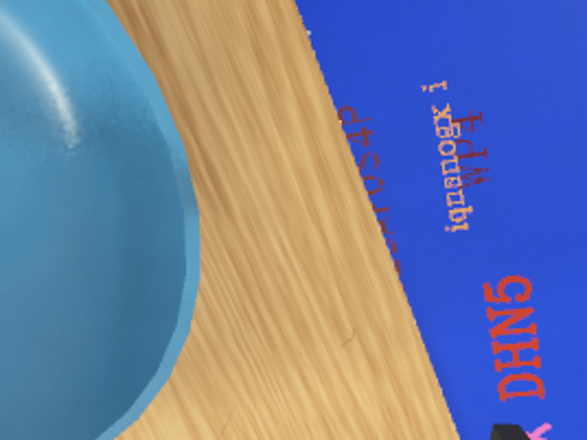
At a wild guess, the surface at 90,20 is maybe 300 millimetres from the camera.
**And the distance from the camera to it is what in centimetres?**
16.8

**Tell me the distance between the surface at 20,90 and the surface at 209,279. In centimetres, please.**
6.8

